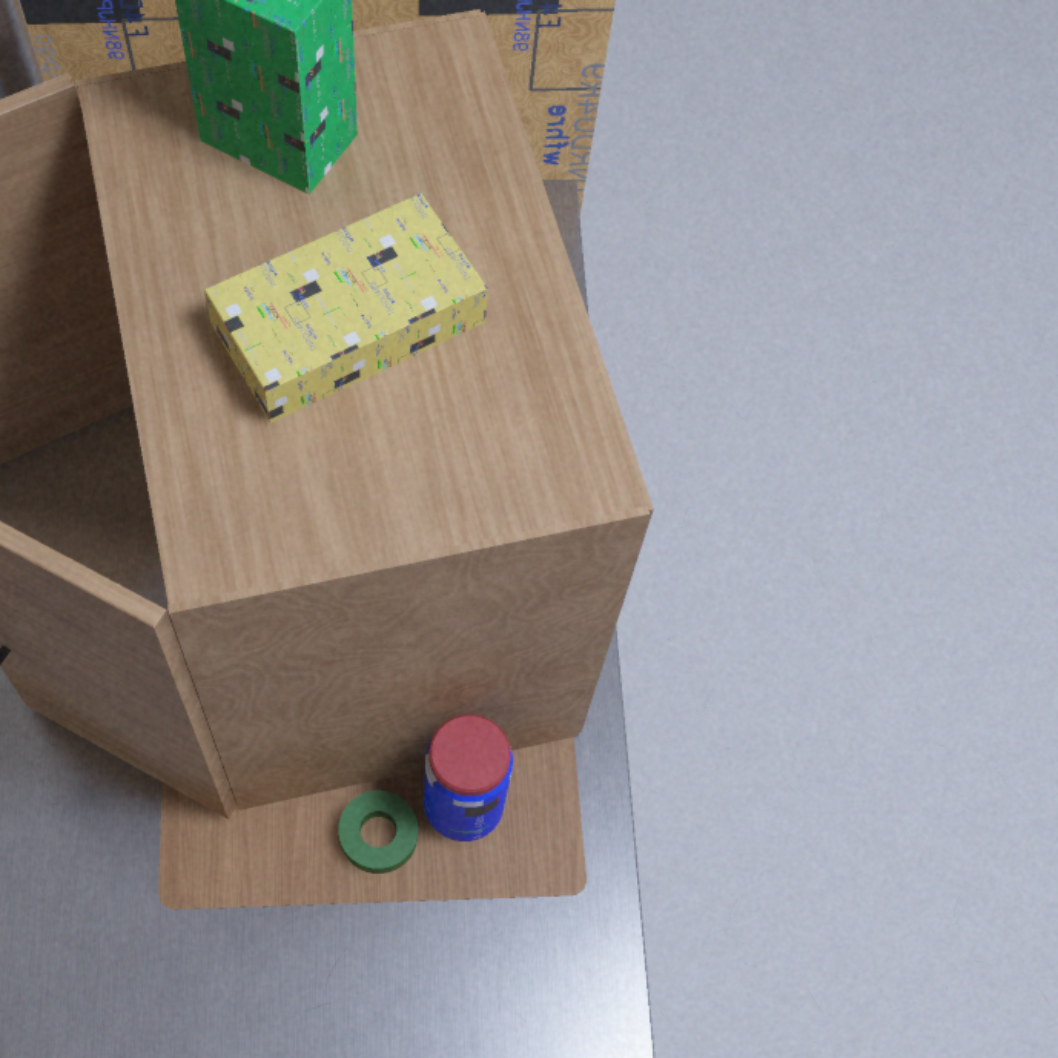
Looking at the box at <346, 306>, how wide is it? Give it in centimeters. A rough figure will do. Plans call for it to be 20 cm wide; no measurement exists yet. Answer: 10 cm
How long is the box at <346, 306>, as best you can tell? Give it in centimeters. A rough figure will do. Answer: 17 cm
